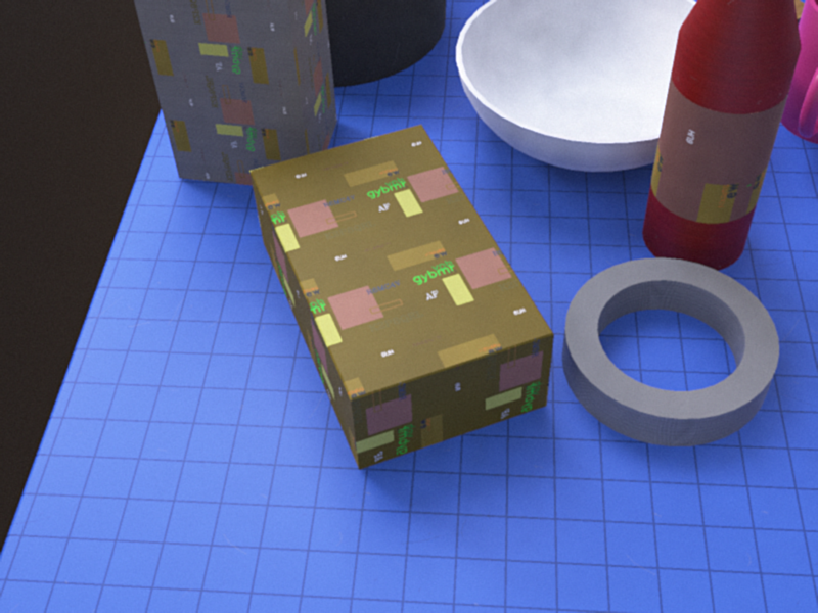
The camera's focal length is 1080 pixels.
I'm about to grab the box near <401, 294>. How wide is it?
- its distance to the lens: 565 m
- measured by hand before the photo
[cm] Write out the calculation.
565 m can't be right, so I'll go by the picture.
Distance from the camera: about 56.5 cm
Opposite edges: (300, 329), (497, 246)
Apparent size = sqrt((497 - 300)^2 + (329 - 246)^2) = 214 px
Actual size = distance from the camera * apparent size / focal length = 56.5 * 214 / 1080 = 11.2 cm
